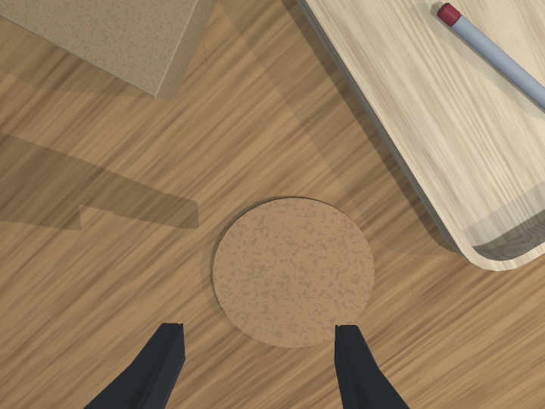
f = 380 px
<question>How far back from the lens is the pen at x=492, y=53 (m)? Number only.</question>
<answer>0.198</answer>
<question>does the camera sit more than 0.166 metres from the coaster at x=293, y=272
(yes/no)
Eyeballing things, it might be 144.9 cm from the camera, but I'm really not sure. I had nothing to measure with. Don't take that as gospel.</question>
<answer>yes</answer>
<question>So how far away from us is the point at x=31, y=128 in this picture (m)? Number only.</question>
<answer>0.219</answer>
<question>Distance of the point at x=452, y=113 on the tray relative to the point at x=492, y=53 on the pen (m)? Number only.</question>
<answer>0.034</answer>
